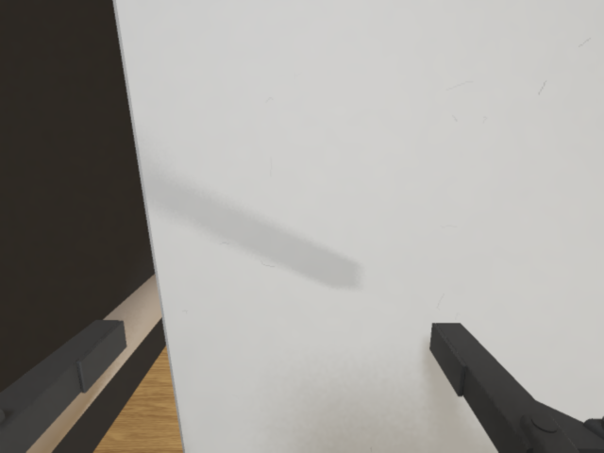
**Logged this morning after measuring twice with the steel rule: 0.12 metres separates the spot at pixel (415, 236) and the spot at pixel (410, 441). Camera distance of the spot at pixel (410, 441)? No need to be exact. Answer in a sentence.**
That's 0.19 metres.

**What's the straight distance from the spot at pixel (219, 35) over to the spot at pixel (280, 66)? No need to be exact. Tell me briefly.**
Straight line: 0.03 metres.

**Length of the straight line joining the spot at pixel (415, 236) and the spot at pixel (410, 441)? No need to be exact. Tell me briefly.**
0.12 metres

